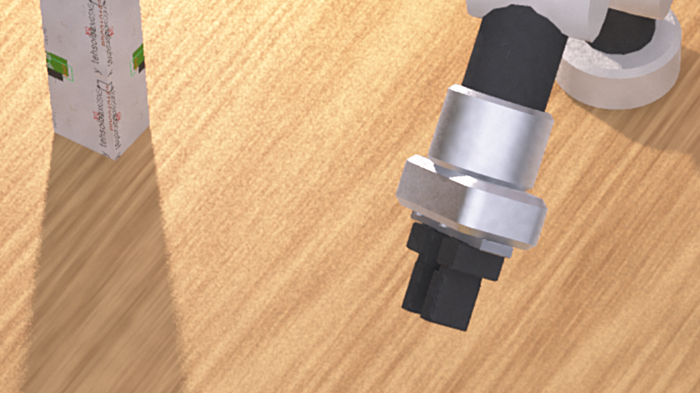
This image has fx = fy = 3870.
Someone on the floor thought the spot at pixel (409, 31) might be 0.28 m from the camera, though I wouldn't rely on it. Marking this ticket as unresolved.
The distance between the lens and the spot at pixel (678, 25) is 2.41 m.
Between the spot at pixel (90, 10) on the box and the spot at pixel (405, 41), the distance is 0.24 m.
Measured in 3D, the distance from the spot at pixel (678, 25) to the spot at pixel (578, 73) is 0.07 m.
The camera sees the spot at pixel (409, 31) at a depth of 2.45 m.
